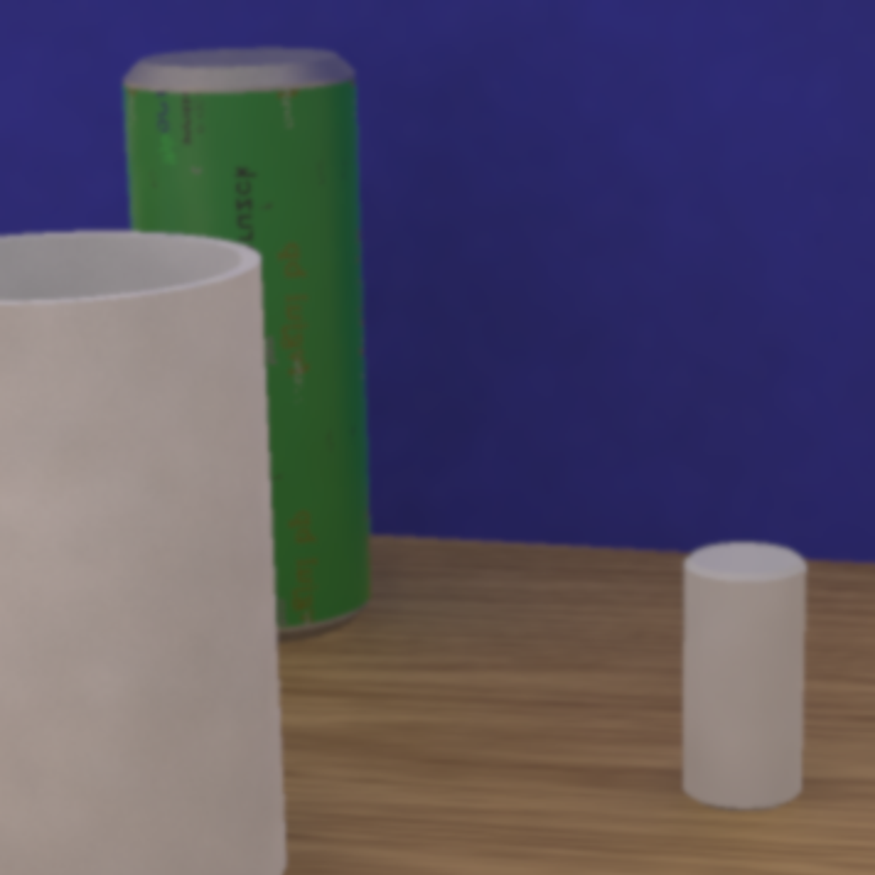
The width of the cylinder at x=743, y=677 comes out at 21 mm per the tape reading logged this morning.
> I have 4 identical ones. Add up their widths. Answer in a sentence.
It works out to 84 mm.
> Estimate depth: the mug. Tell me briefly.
392 mm.
